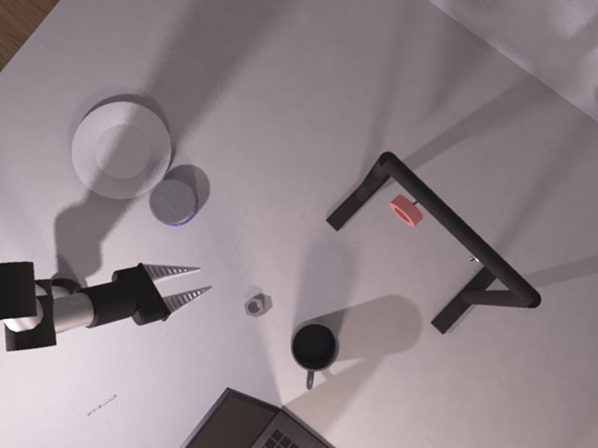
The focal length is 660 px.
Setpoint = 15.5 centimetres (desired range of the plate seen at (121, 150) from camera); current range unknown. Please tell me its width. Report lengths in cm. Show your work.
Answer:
Depth: about 121.7 cm
Edge pixels: (72, 150), (170, 150)
Size in pixels = 170 - 72 = 98 px
Real size = depth * size in pixels / focal length = 121.7 * 98 / 660 = 18.1 cm
